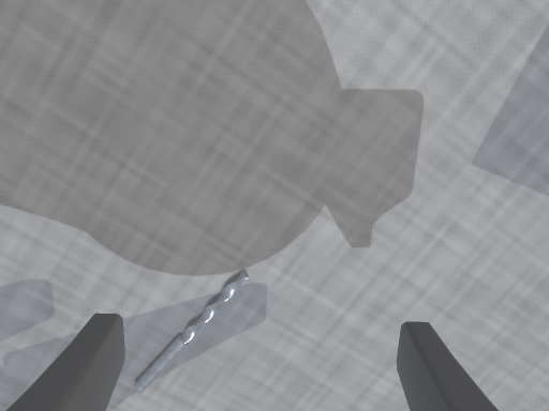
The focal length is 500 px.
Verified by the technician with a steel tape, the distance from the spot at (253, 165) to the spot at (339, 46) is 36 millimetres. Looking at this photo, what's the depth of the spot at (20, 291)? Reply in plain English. 138 millimetres.
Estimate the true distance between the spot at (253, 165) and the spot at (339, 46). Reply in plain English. Straight line: 36 millimetres.
